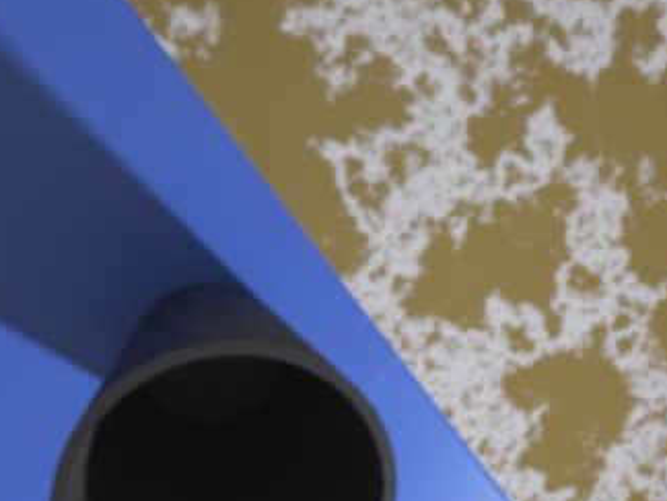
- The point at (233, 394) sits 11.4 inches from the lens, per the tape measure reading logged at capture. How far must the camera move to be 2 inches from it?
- Going by the figure you gave, it's 9.4 inches.
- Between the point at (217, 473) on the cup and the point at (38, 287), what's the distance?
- It comes to 3.2 inches.
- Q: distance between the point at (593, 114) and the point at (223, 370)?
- 38.5 inches
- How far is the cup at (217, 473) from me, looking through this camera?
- The camera is 10.2 inches from the cup at (217, 473).
